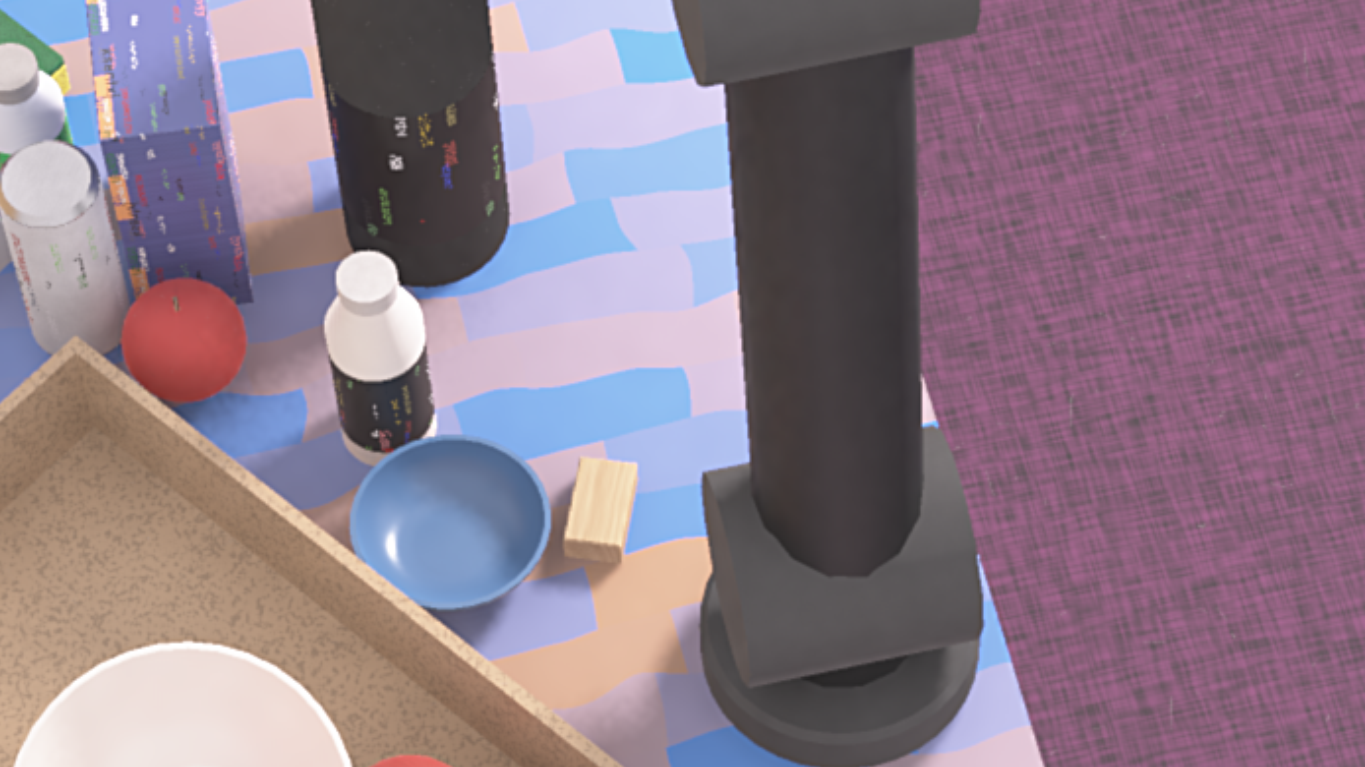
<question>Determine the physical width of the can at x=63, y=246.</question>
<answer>0.05 m</answer>
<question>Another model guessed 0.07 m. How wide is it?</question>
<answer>0.05 m</answer>
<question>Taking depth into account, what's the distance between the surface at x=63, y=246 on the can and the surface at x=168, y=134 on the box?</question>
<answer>0.08 m</answer>
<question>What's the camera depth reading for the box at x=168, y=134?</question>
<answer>2.29 m</answer>
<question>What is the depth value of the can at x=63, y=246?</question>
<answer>2.32 m</answer>
